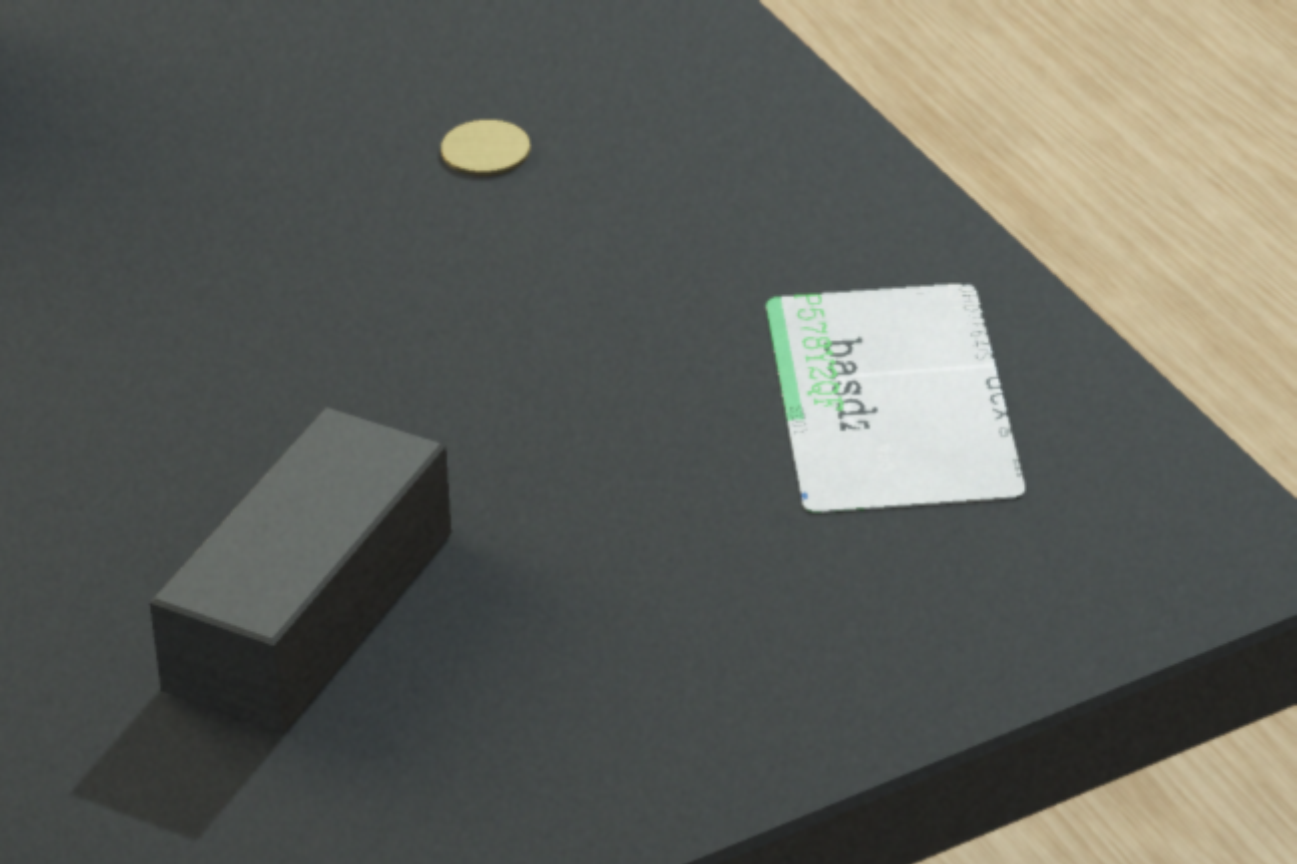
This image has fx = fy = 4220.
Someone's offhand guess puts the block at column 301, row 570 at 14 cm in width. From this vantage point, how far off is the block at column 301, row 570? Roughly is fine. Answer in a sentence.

Measured from the camera, the block at column 301, row 570 is 97 cm away.

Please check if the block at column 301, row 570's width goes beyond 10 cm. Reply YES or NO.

NO

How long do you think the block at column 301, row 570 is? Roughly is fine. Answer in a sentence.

The overall length of the block at column 301, row 570 works out to 8 cm.

